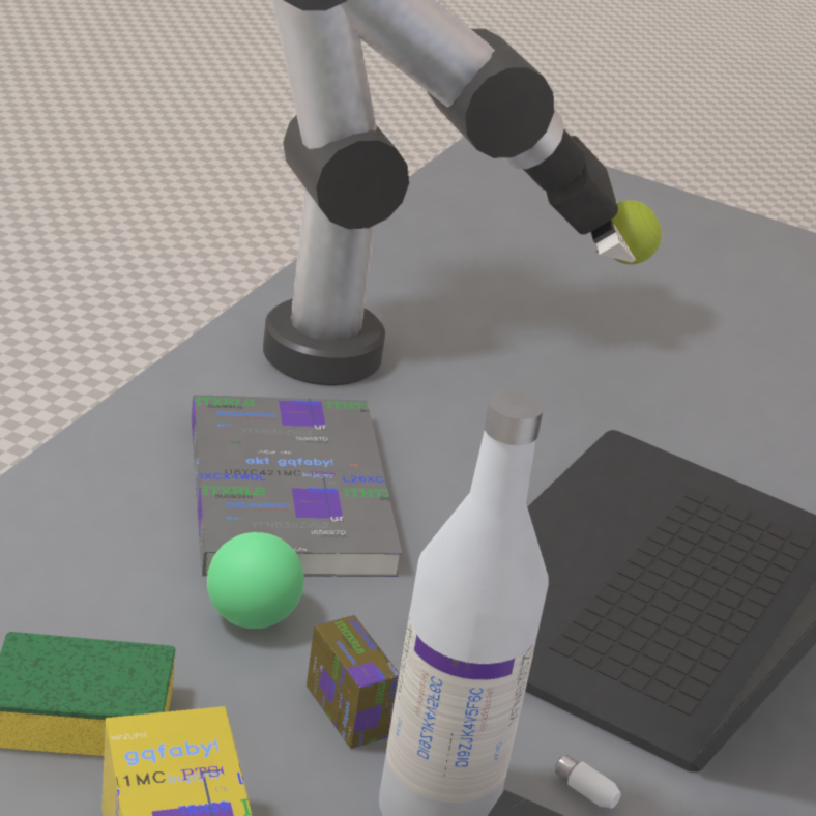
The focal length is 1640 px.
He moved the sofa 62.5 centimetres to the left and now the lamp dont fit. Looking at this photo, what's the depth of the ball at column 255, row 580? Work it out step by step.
Physical size ≈ 6.5 cm
Edges: (207, 580), (303, 580)
Size in pixels = 303 − 207 = 96 px
Depth = focal length × physical size / size in pixels = 1640 × 6.5 / 96 = 111.0 cm
